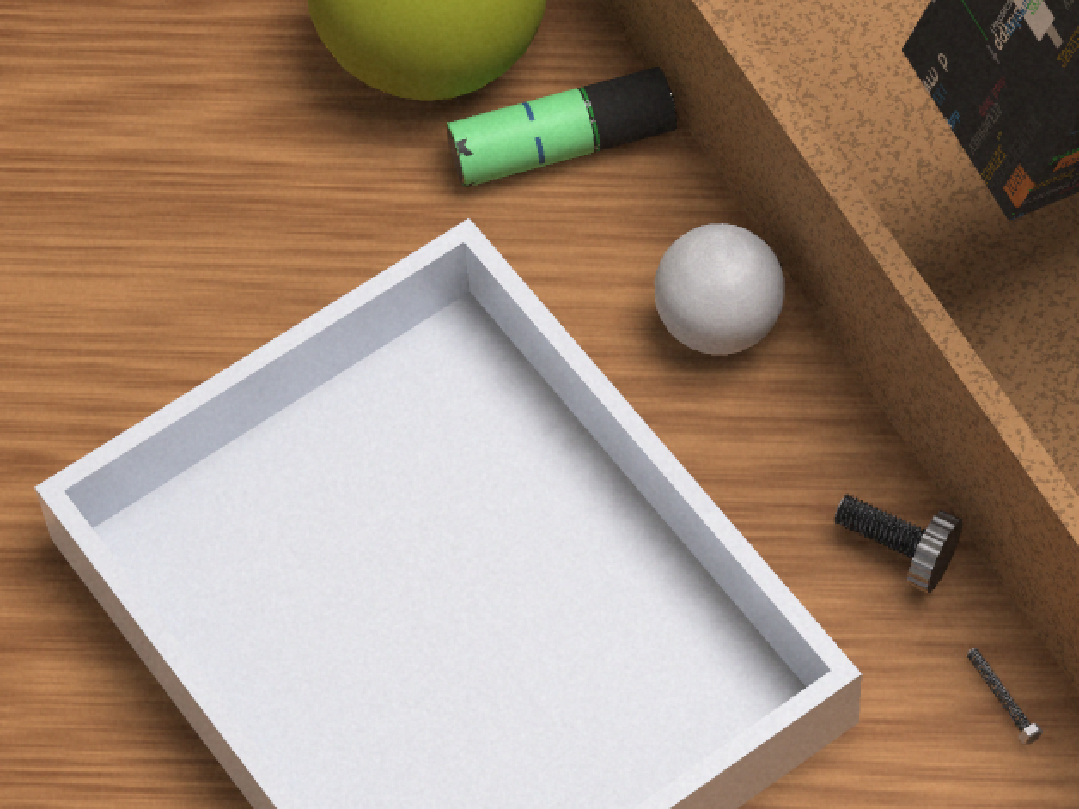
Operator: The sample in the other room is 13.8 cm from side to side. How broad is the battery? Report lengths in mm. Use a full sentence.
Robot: The width across the battery works out to 20 mm.
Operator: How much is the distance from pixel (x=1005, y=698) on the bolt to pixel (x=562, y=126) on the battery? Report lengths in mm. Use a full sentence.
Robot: The segment joining pixel (x=1005, y=698) on the bolt and pixel (x=562, y=126) on the battery has a length of 232 mm.
